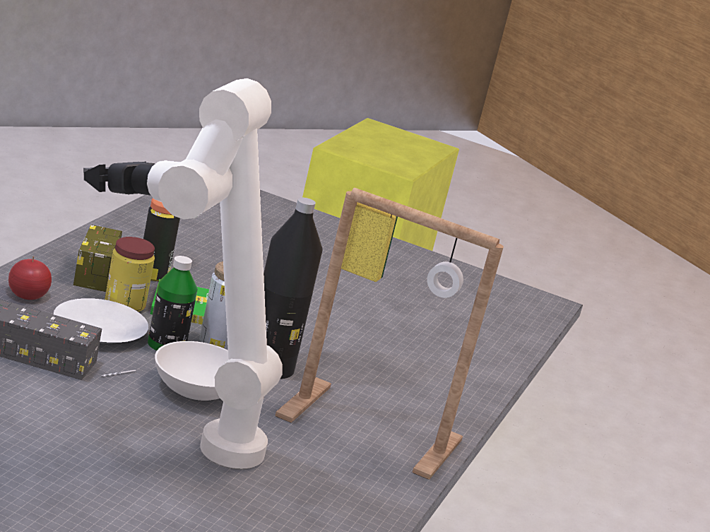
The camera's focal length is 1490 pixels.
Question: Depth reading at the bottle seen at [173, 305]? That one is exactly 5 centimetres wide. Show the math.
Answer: Real span = 5.0 cm, as given
Opposite edges: (155, 300), (194, 307)
Apparent span = √((194 − 155)² + (307 − 300)²) = 40 px
Distance = focal length × real span / apparent span = 1490 × 5.0 / 40 = 186.2 cm
